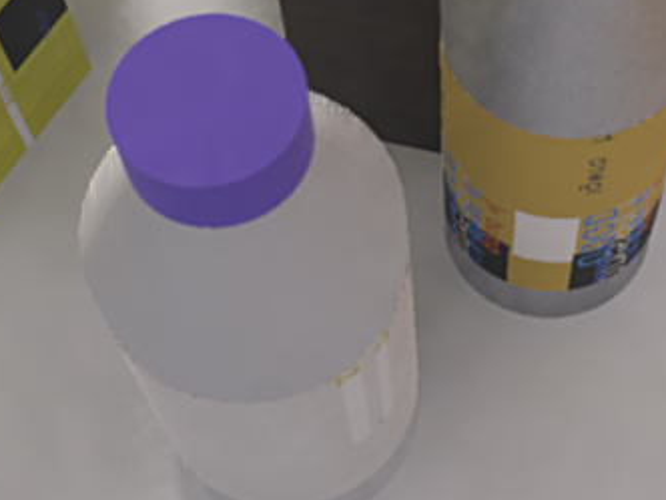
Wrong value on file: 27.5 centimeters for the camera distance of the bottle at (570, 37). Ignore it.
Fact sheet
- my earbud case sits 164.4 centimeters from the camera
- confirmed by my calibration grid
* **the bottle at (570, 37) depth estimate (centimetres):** 24.7
